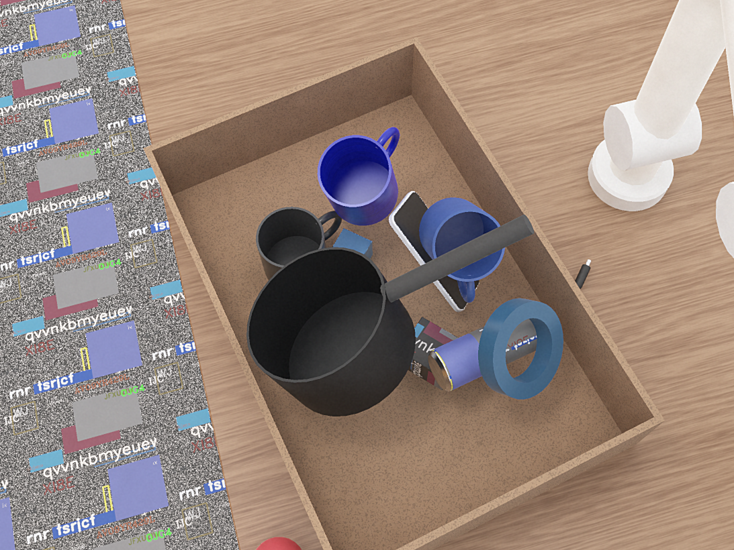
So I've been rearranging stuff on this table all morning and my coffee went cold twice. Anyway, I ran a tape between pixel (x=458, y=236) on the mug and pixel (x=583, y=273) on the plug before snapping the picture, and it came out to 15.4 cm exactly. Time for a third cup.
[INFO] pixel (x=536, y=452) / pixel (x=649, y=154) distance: 32.2 cm
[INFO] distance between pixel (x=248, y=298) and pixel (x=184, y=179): 16 cm
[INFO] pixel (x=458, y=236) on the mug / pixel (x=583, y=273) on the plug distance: 15.4 cm
